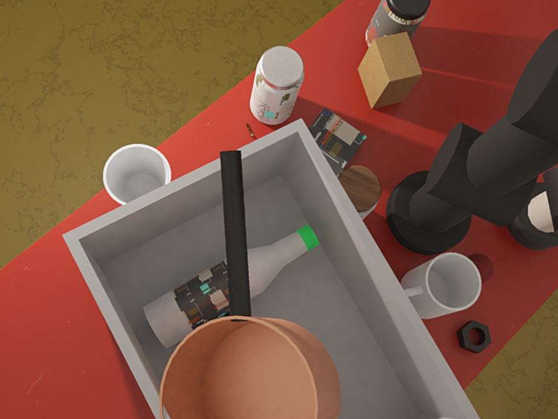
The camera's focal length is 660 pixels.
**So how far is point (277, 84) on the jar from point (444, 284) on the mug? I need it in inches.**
14.3 in

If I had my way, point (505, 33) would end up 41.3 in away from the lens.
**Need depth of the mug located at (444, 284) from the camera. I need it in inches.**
36.2 in

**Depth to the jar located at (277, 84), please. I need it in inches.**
32.7 in

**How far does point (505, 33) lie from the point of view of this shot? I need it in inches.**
41.1 in

